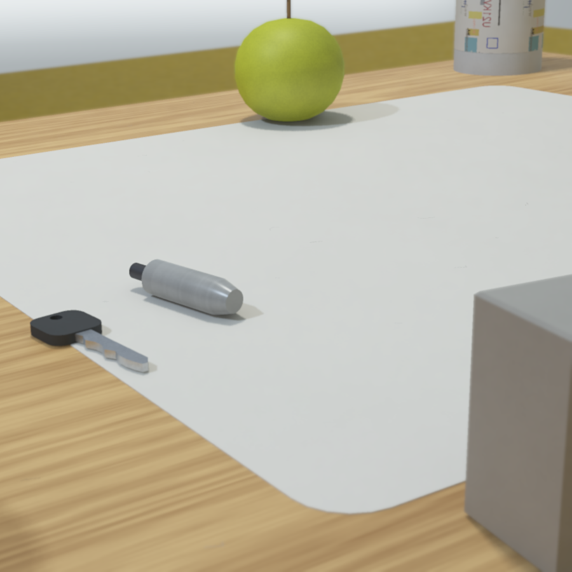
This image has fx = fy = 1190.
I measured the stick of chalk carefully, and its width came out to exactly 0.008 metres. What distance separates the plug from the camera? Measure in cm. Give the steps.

Actual size: about 1.1 cm
Endpoints: (180, 303), (191, 269)
Size in pixels = sqrt((191 - 180)^2 + (303 - 269)^2) = 36 px
Depth = focal length * actual size / size in pixels = 1190 * 1.1 / 36 = 36.4 cm
